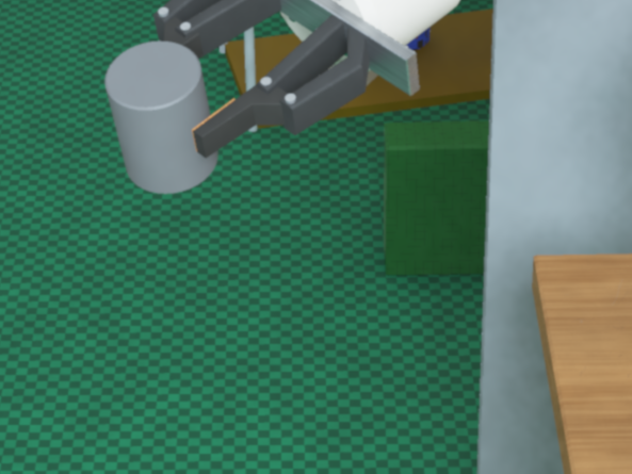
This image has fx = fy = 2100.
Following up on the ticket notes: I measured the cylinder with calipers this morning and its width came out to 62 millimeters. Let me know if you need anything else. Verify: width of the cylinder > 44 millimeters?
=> yes
